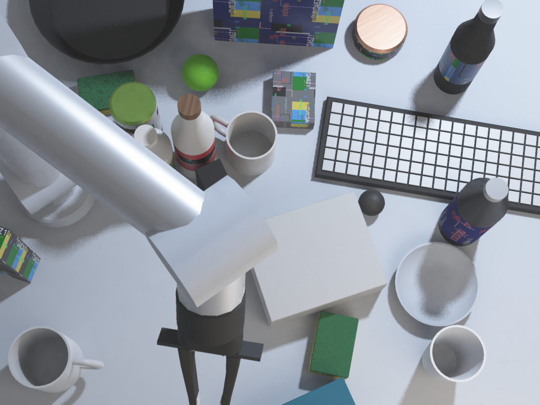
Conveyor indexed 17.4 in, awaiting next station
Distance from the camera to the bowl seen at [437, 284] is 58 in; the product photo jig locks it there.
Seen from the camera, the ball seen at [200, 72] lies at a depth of 58.9 in.
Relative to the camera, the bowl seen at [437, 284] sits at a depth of 58 in.
